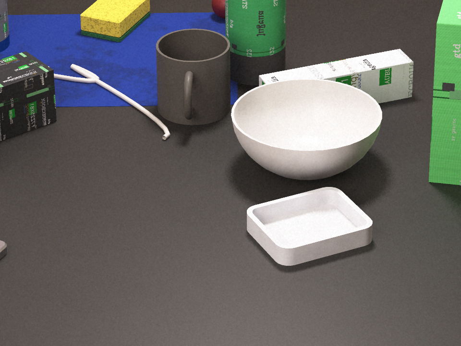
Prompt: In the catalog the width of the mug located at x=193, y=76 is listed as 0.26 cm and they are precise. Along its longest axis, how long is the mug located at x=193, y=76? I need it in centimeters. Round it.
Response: My estimate is 12 cm.

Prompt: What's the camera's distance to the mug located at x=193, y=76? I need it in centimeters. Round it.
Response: 239 cm.

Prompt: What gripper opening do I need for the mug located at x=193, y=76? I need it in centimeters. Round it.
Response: Roughly 9 cm. The 0.26 cm figure must have the wrong number or unit.

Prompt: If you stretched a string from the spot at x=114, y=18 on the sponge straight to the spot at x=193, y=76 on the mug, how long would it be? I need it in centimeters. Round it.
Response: Looks like 26 cm.

